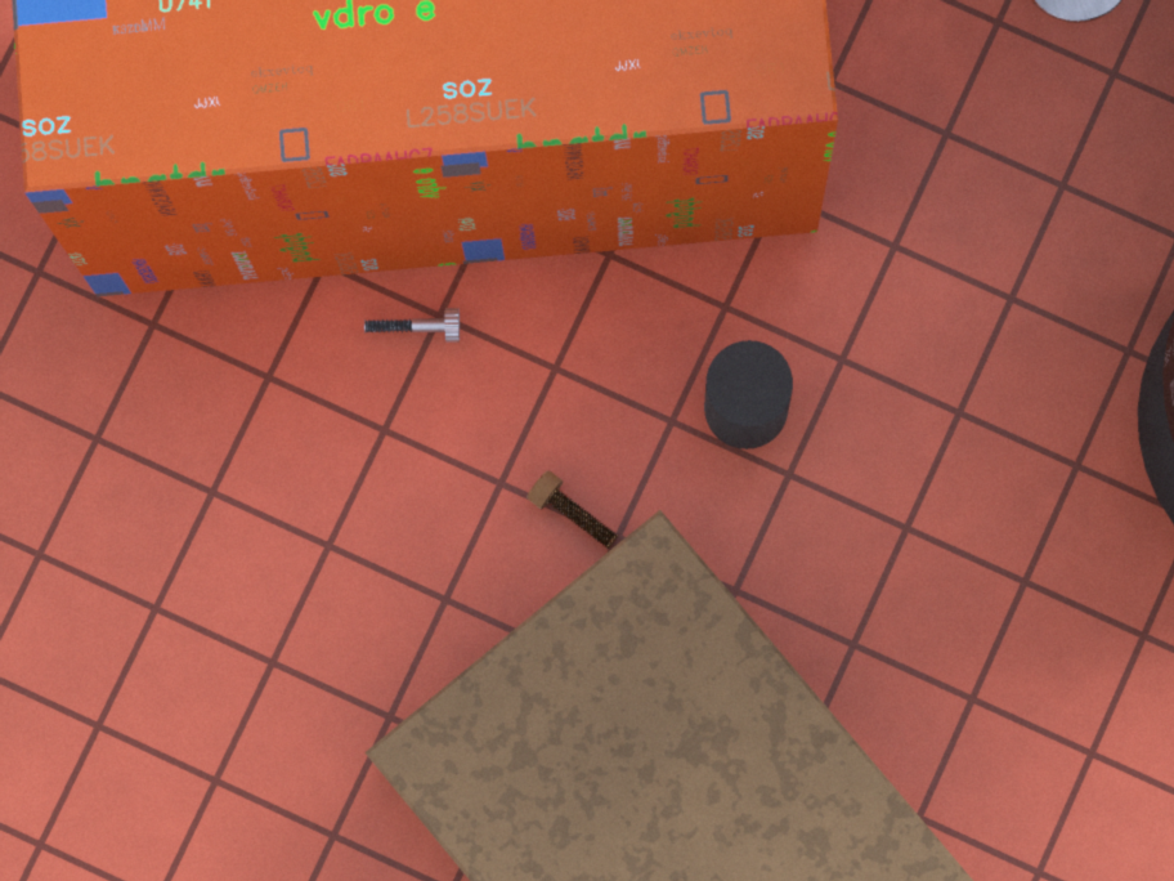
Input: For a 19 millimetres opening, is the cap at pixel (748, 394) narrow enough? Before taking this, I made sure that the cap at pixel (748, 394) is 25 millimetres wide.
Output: Nope
